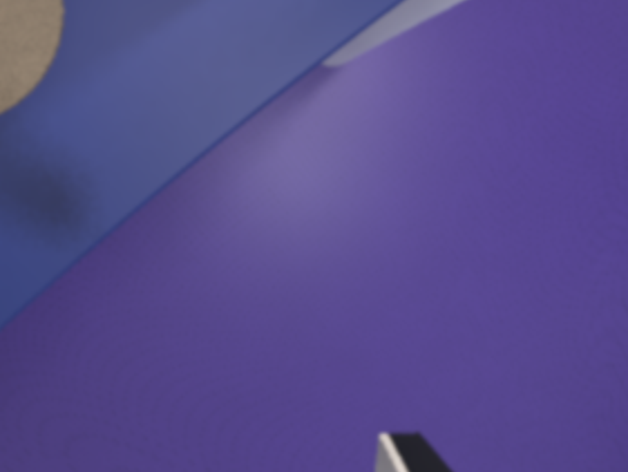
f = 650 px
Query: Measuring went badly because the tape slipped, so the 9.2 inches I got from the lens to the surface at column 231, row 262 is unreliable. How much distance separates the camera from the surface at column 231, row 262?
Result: Approximately 47.6 inches.
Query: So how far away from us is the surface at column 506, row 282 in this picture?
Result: Approximately 50.9 inches.
